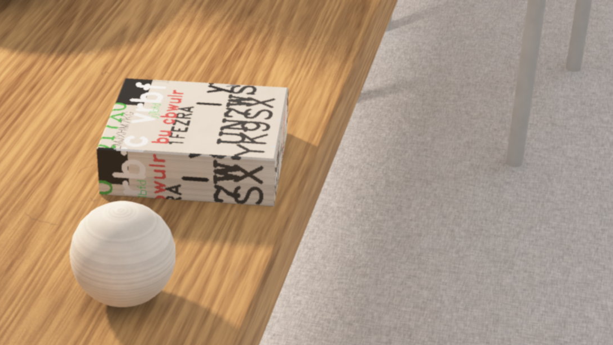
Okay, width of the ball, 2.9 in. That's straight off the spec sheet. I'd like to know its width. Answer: 2.9 in wide.
